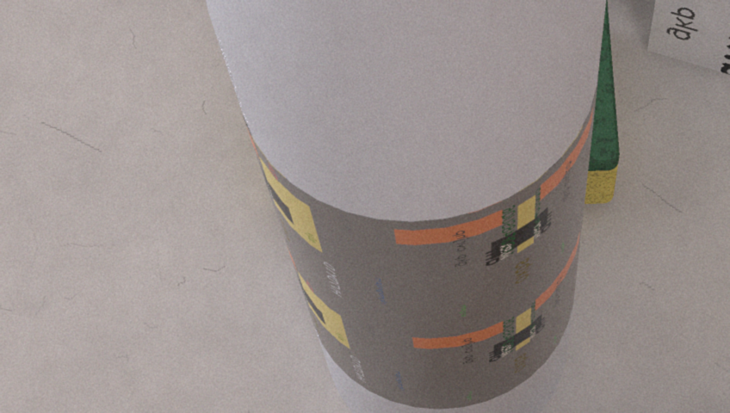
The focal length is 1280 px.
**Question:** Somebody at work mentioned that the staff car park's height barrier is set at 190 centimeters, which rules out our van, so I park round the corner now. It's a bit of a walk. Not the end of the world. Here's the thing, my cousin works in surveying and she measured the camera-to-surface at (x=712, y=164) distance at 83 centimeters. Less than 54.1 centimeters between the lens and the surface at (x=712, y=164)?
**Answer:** no

